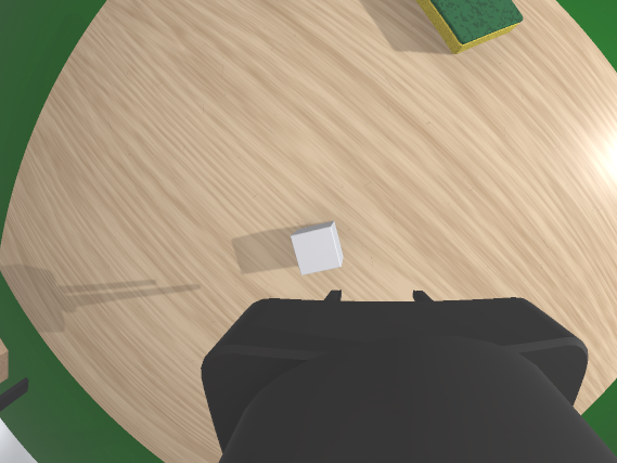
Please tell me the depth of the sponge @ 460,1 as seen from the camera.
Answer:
It's roughly 17.4 centimeters from the lens.
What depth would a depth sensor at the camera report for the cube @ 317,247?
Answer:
Around 22.3 centimeters.
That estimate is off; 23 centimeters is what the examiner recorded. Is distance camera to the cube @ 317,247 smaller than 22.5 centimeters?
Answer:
No
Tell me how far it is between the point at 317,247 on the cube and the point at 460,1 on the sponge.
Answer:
Straight line: 22.7 centimeters.
